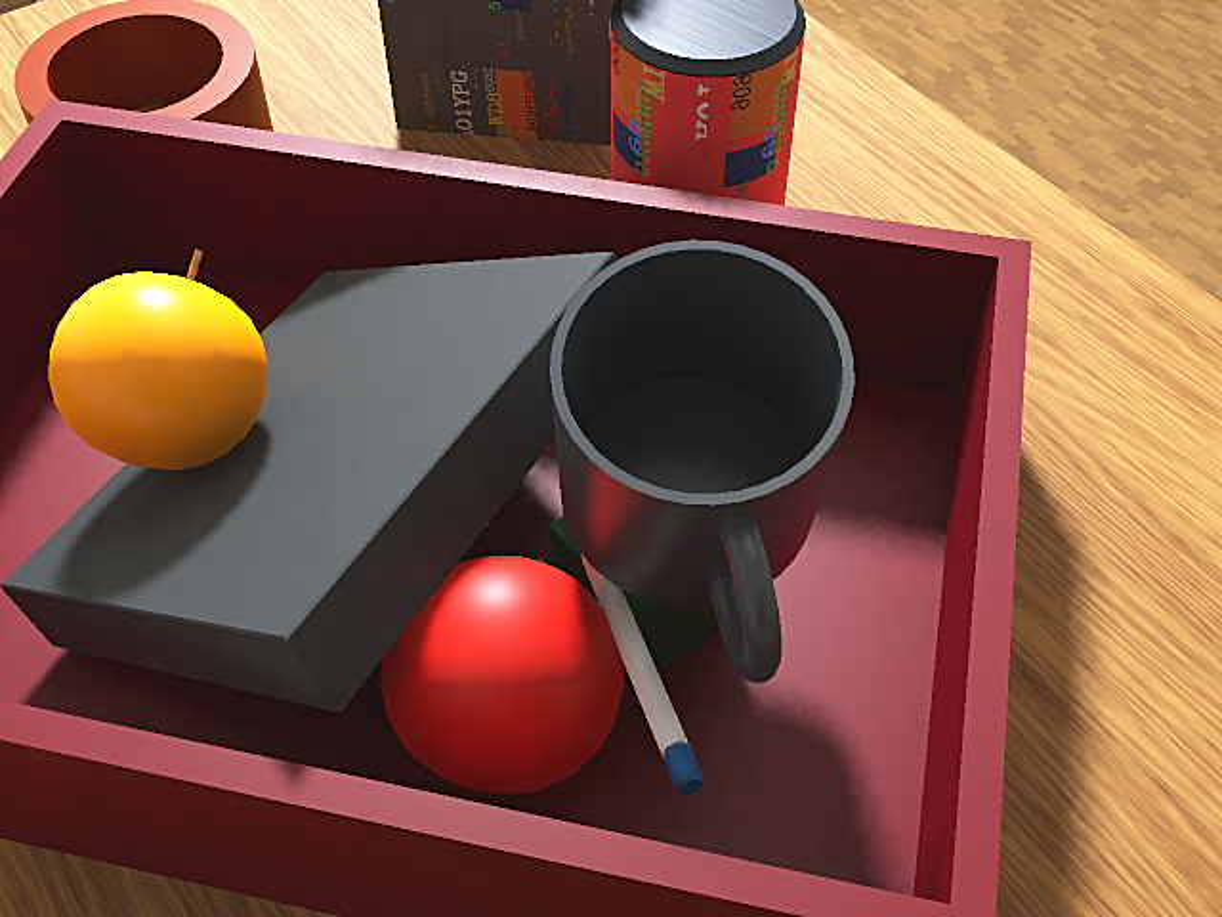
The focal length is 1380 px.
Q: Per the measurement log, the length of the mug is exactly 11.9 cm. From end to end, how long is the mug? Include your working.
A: Physical size = 11.9 cm, as given
No estimate is needed, so the answer is 11.9 cm.
